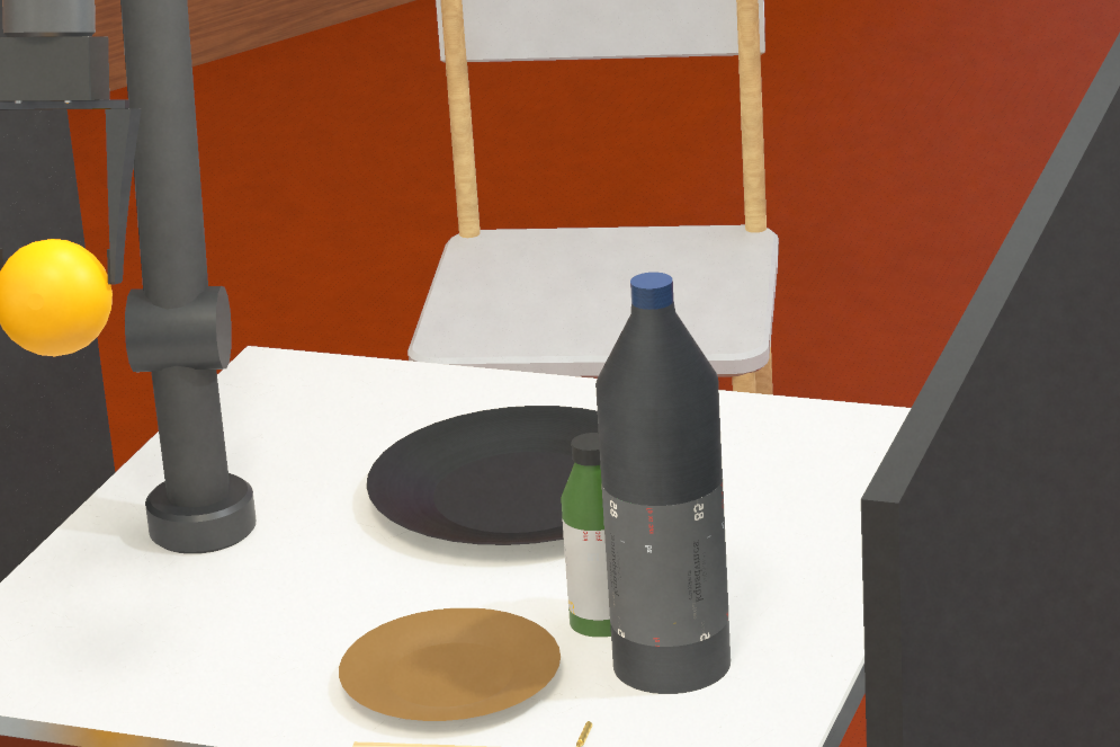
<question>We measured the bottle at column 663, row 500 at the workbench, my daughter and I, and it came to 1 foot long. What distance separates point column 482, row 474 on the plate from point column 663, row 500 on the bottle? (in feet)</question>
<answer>1.3 feet.</answer>
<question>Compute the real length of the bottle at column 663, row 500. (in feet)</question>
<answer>1 foot.</answer>
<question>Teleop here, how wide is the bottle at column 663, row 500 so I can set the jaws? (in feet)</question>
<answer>0.3 feet.</answer>
